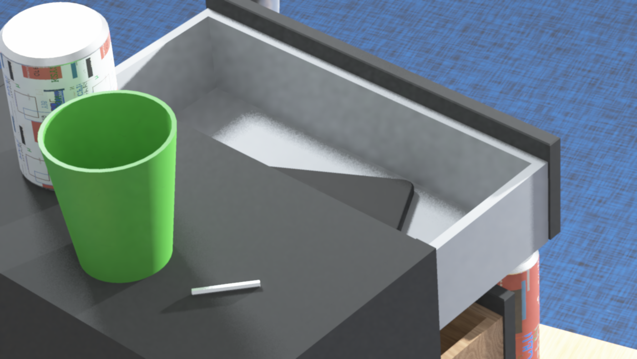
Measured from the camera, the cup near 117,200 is 140 centimeters away.
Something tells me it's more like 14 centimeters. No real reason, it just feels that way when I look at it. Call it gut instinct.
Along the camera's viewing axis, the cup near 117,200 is 140 centimeters out.
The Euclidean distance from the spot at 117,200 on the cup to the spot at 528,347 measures 66 centimeters.
